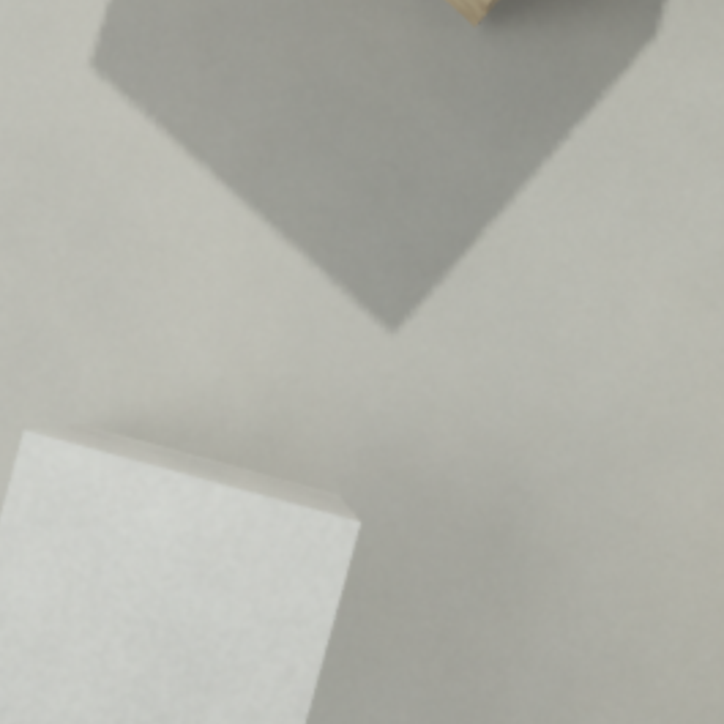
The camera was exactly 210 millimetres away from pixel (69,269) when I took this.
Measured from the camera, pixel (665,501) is 216 millimetres away.
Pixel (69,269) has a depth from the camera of 210 millimetres.
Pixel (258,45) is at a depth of 213 millimetres.
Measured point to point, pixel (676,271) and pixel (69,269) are 92 millimetres apart.
